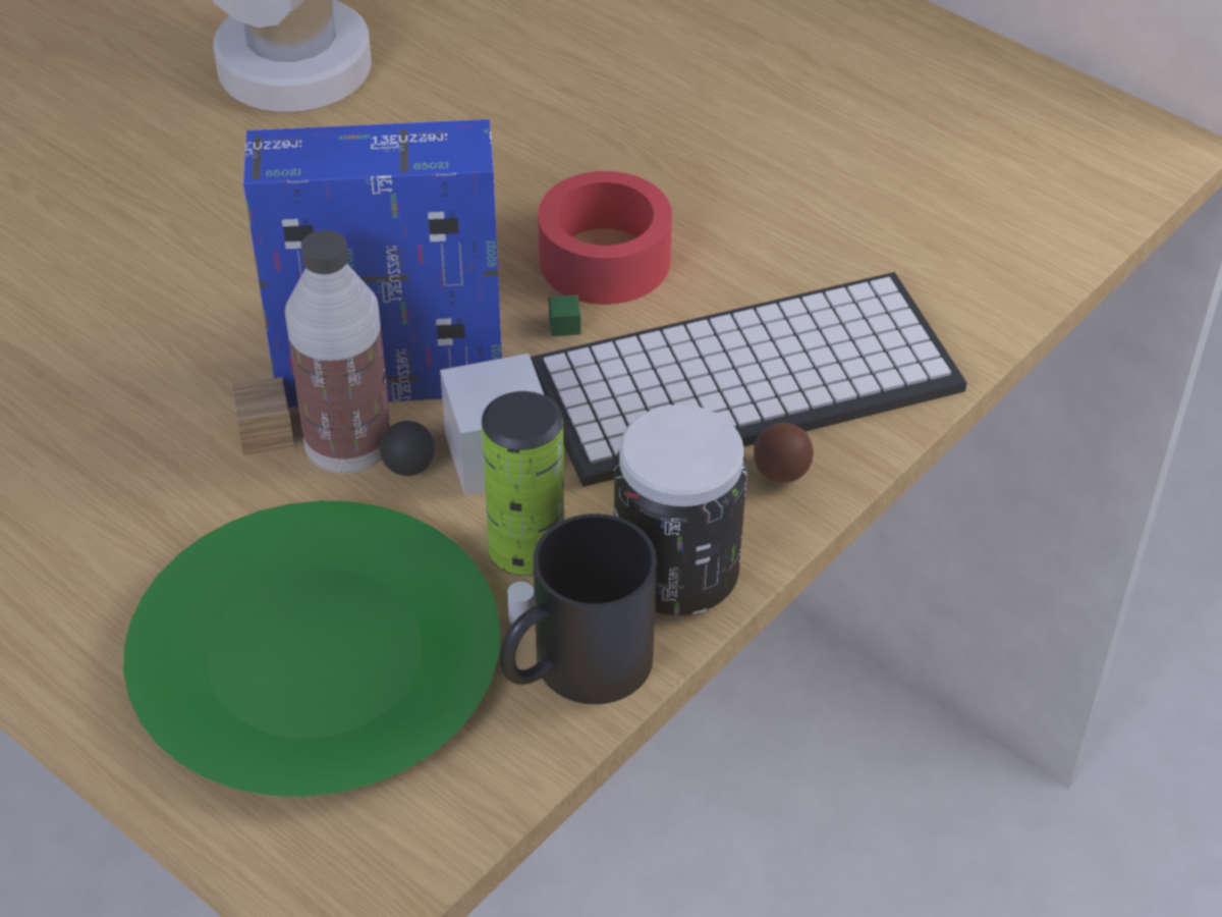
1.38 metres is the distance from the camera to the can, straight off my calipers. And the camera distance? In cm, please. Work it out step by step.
Distance ≈ 138.0 cm (given)
Answer: 138.0 cm
